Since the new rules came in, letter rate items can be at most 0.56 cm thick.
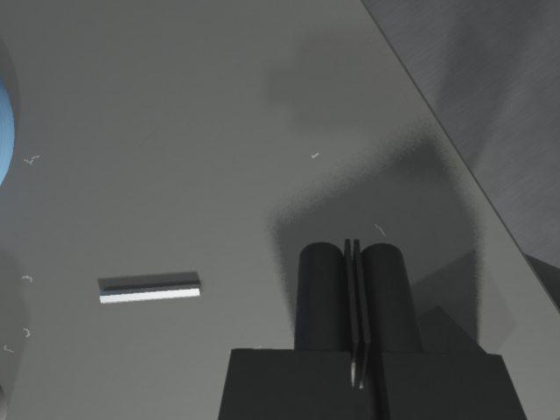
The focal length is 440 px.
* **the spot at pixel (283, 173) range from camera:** 22 cm
